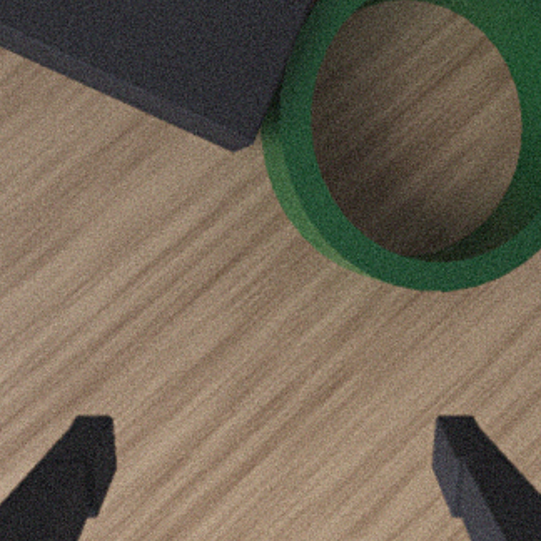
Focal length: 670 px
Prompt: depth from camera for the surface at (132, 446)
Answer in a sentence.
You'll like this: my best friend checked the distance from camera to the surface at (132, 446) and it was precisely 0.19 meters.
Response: The surface at (132, 446) sits 0.19 meters from the camera.

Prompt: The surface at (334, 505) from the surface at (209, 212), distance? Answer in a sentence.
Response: The Euclidean distance from the surface at (334, 505) to the surface at (209, 212) measures 0.098 meters.

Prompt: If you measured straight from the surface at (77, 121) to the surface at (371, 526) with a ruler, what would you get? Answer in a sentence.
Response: Between the surface at (77, 121) and the surface at (371, 526), the distance is 0.149 meters.

